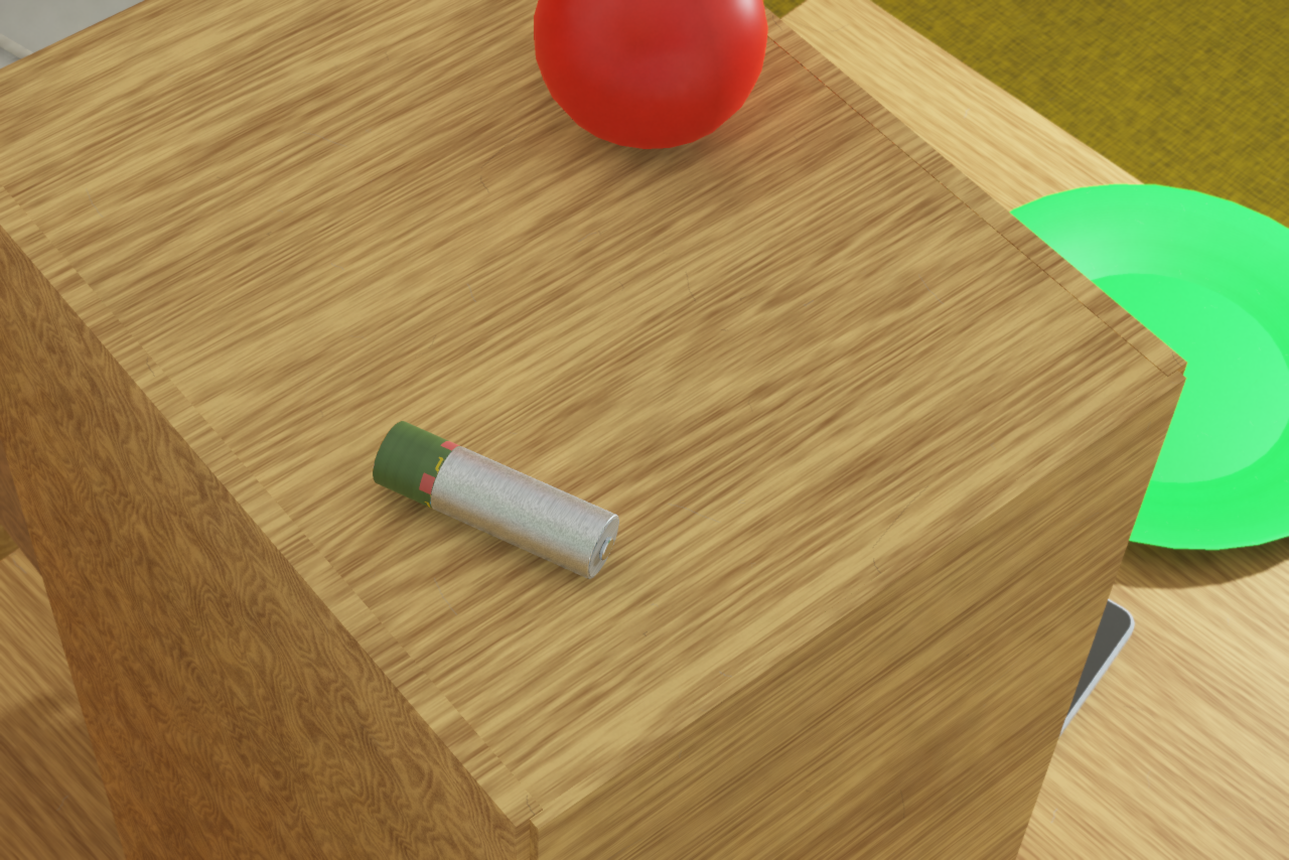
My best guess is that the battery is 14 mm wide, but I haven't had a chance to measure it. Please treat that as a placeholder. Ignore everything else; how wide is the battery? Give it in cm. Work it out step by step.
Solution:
Distance ≈ 61.6 cm
Endpoints: (481, 530), (509, 468)
Span in pixels = √((509 − 481)² + (530 − 468)²) = 68 px
Focal length ≈ 2350 px
Actual span = distance × span in pixels ÷ focal length = 61.6 × 68 ÷ 2350 = 1.8 cm
